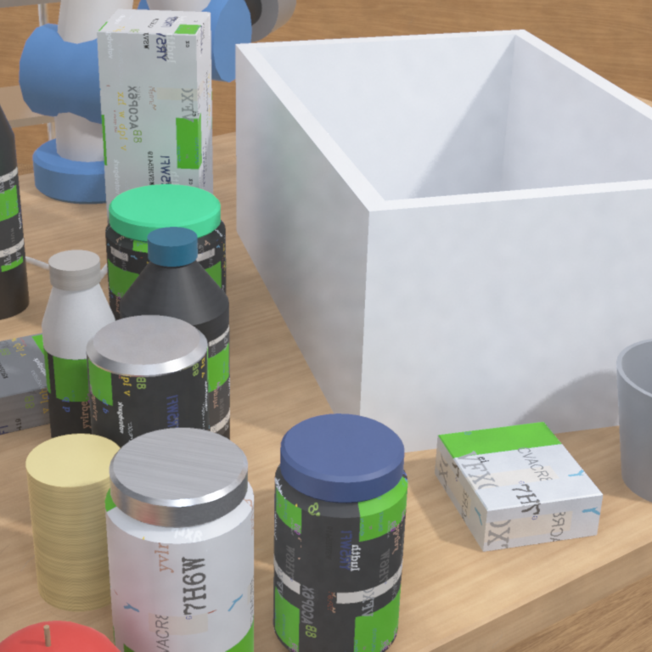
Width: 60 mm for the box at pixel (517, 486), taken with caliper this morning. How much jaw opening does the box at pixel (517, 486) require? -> 60 mm wide.
